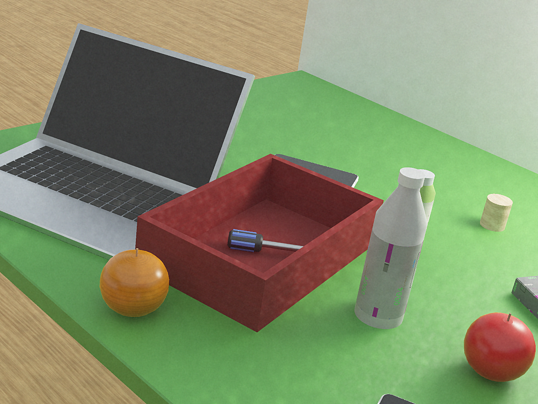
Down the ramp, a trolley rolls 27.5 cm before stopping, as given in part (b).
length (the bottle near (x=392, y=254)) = 20.9 cm.
